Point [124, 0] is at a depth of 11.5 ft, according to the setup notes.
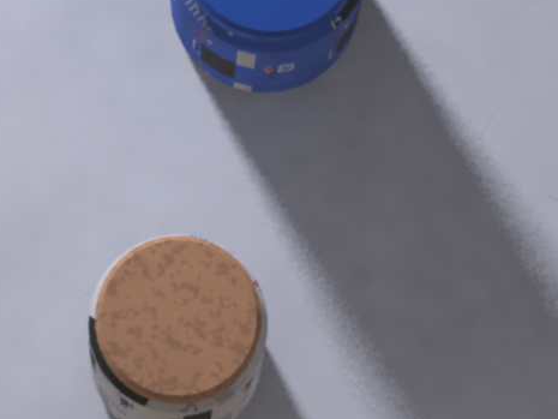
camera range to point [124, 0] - 11.5 ft
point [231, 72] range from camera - 11.3 ft
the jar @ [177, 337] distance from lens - 10.8 ft
